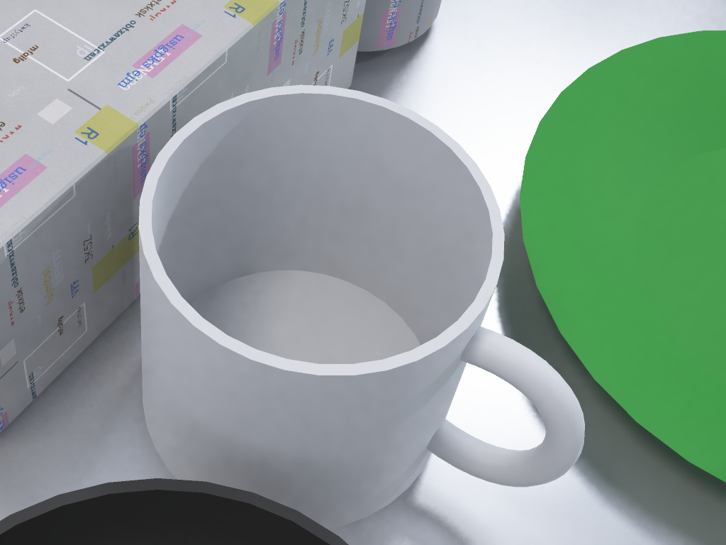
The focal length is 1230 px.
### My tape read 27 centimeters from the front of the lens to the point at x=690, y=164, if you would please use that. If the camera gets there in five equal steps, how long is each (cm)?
5.4 centimeters

